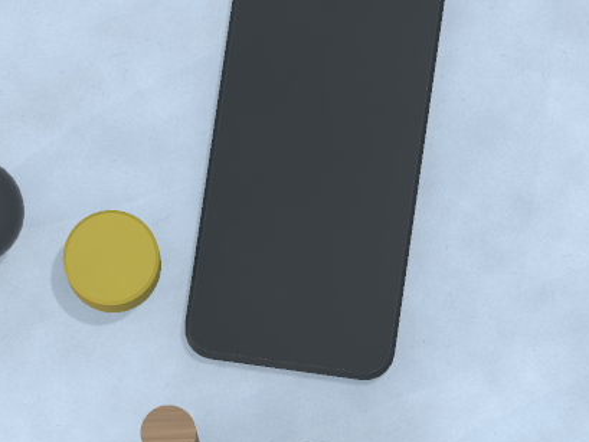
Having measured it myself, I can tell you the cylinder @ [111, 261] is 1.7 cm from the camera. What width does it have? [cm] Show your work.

1.7 cm can't be right, so I'll go by the picture.
Depth ≈ 170.4 cm
Endpoints: (64, 261), (160, 261)
Size in pixels = 160 - 64 = 96 px
Focal length ≈ 4700 px
True size = depth * size in pixels / focal length = 170.4 * 96 / 4700 = 3.5 cm
